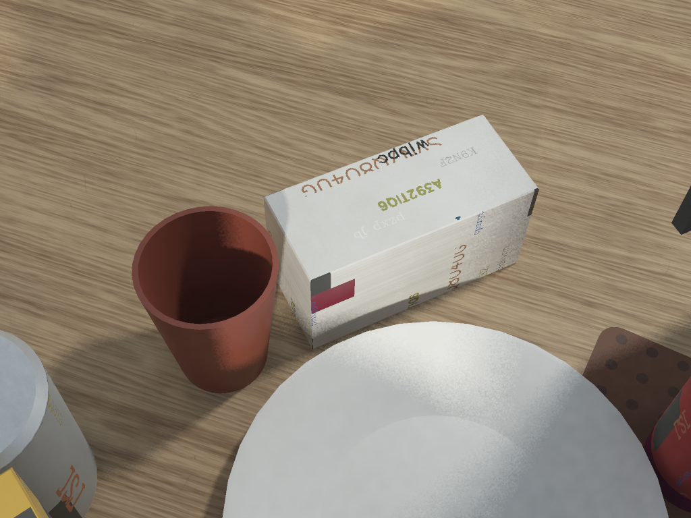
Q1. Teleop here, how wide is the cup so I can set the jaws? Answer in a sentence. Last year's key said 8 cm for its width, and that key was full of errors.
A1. I'd estimate 6.7 cm.

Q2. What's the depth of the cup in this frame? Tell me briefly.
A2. About 52 cm from the camera.

